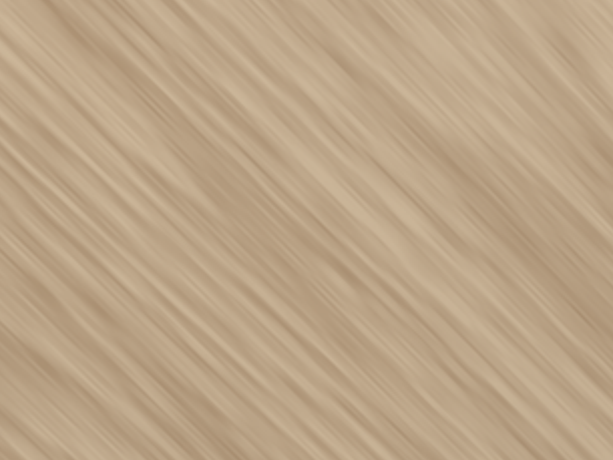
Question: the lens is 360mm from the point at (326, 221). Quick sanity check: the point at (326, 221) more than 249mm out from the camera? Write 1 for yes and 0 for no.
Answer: 1

